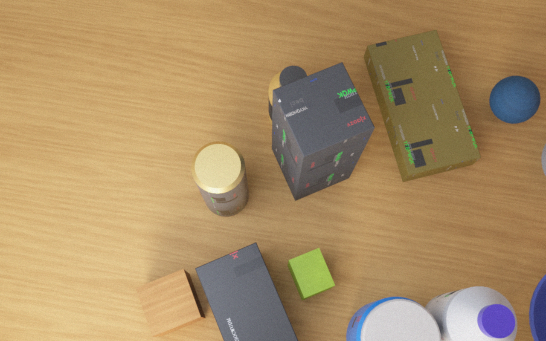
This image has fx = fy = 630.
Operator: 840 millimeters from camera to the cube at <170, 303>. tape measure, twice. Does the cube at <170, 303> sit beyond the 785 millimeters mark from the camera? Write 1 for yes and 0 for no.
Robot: 1
